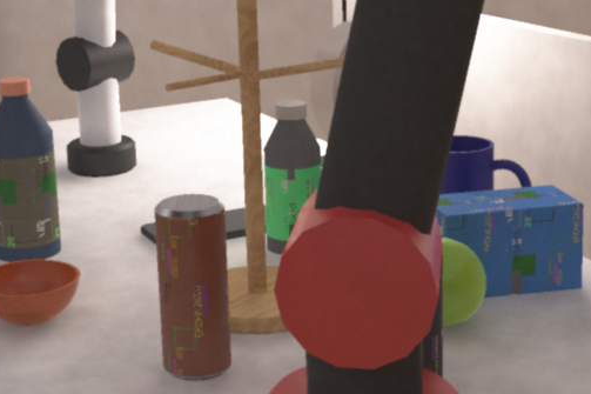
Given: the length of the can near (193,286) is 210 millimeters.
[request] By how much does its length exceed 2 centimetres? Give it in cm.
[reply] 19 centimetres
